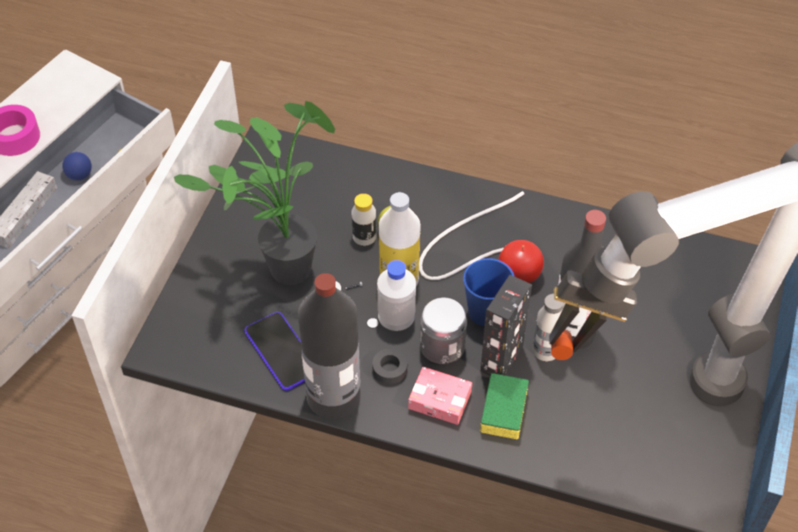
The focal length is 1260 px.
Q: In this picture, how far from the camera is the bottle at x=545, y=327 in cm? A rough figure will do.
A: The bottle at x=545, y=327 sits about 202 centimetres away.
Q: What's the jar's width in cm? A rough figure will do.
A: That'd be about 7 centimetres.
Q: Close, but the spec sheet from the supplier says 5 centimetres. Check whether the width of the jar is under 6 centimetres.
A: Yes.
